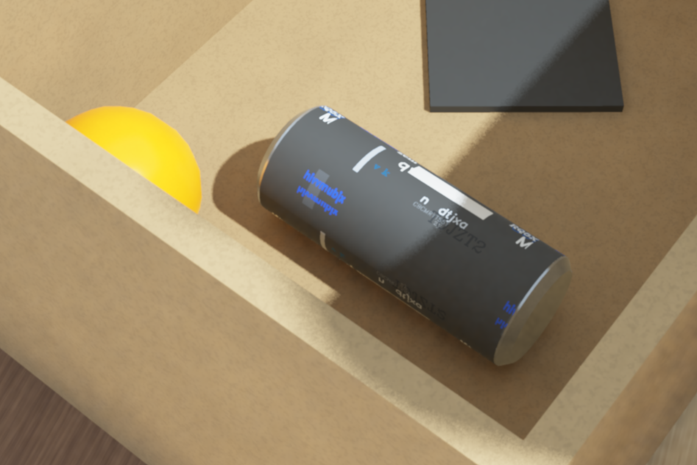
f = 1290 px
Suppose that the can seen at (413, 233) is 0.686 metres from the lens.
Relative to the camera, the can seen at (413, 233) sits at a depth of 0.686 metres.
